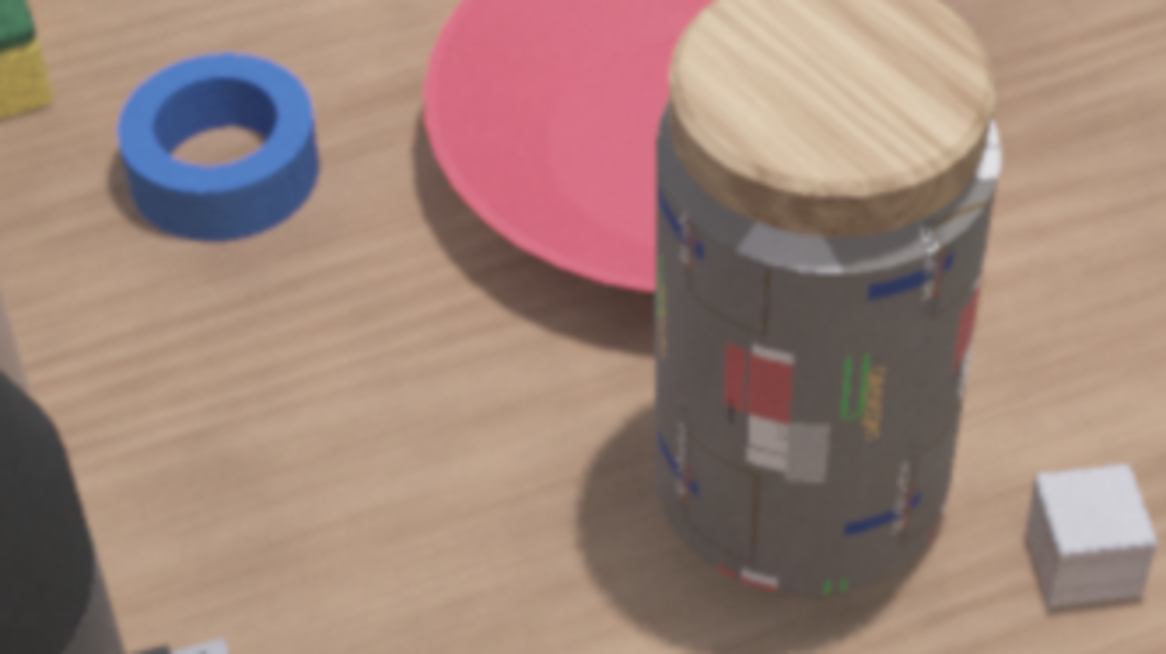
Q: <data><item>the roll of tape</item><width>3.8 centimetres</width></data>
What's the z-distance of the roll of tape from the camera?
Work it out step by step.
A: Actual size: about 3.8 cm (from the question)
Opposite edges: (120, 146), (316, 146)
Size in pixels = 316 - 120 = 196 px
Focal length: about 2410 px
Depth = focal length * actual size / size in pixels = 2410 * 3.8 / 196 = 46.7 cm
